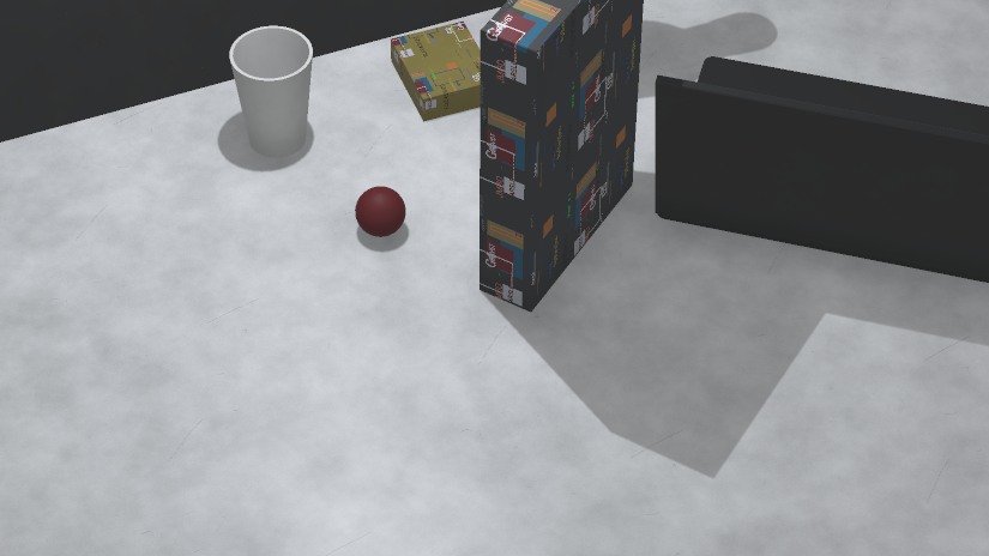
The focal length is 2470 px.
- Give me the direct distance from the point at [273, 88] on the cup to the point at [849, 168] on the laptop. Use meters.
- 0.5 meters
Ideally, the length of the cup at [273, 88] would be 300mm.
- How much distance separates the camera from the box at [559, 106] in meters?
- 1.95 meters
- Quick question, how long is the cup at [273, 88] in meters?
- 0.12 meters
